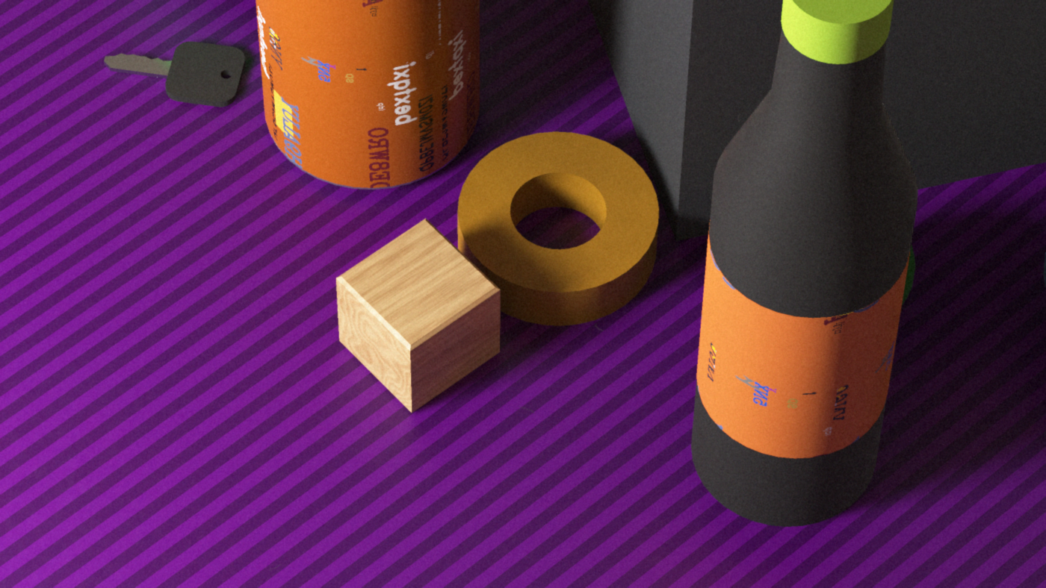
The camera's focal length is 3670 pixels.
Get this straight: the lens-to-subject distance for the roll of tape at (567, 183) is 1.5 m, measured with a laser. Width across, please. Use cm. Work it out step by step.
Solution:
Distance: about 150.0 cm (from the question)
Endpoints: (458, 229), (657, 229)
Span in the image = 657 - 458 = 199 px
Actual span = distance * span in the image / focal length = 150.0 * 199 / 3670 = 8.1 cm
